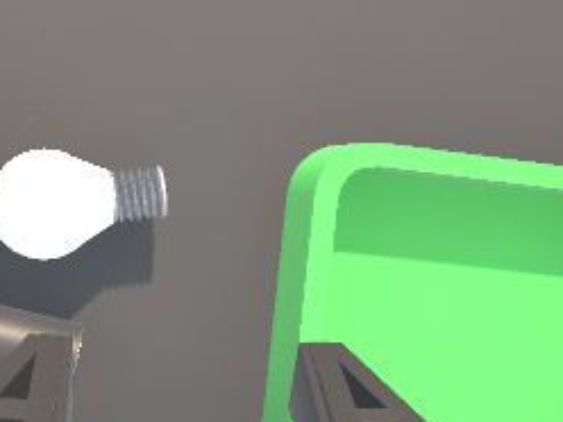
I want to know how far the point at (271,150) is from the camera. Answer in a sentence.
The camera is 22.9 cm from the point at (271,150).
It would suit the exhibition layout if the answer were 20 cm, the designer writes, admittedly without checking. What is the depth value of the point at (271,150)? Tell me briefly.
About 22.9 cm.
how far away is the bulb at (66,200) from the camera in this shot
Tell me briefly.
Somewhere near 18.7 cm.
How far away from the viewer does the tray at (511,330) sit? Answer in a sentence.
It's about 24.8 cm away.
